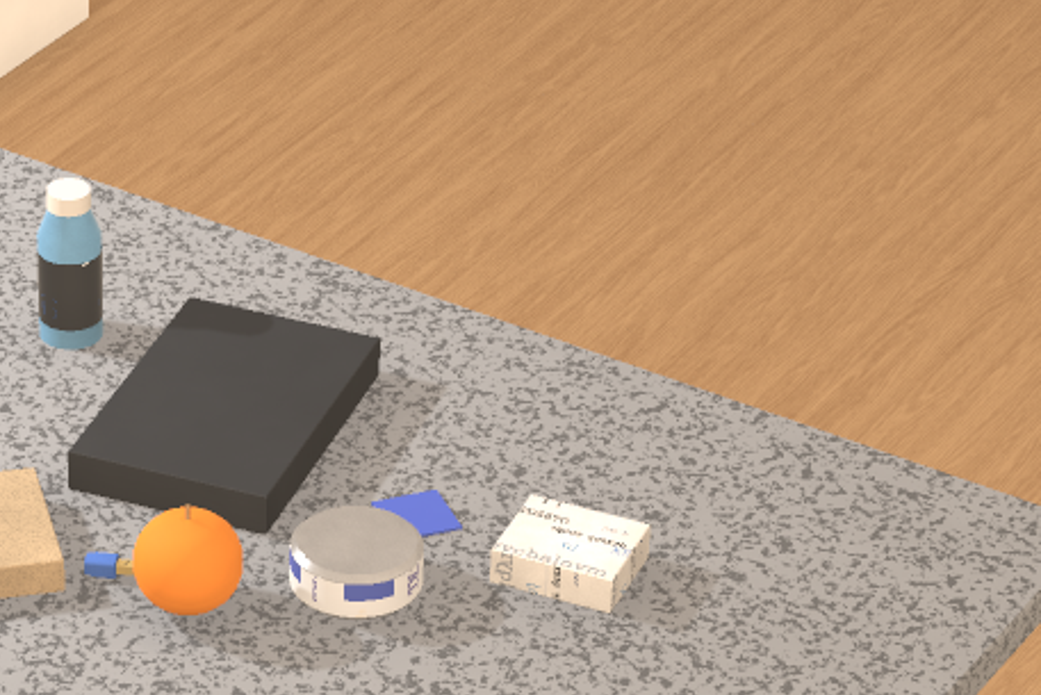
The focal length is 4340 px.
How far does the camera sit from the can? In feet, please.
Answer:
It's roughly 9 feet from the lens.
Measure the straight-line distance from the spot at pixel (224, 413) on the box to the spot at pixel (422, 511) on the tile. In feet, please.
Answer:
Roughly 0.5 feet in a straight line.
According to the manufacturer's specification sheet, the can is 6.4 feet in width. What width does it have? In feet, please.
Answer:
6.4 feet can't be right. It looks like about 0.3 feet.
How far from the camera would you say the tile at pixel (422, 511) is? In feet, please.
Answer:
Somewhere near 9.3 feet.
